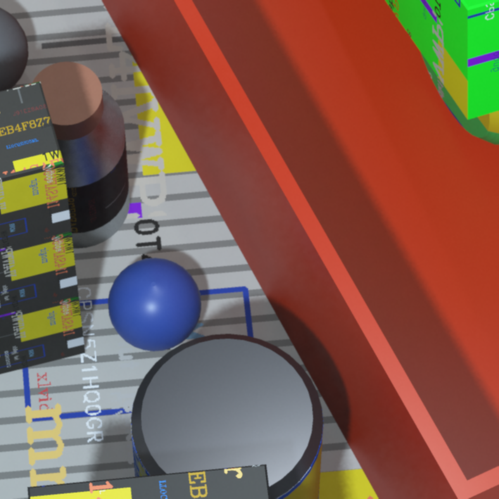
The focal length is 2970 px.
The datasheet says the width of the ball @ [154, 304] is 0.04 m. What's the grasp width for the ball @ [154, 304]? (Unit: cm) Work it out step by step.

True size ≈ 4.0 cm (your figure)
So the width is 4.0 cm.
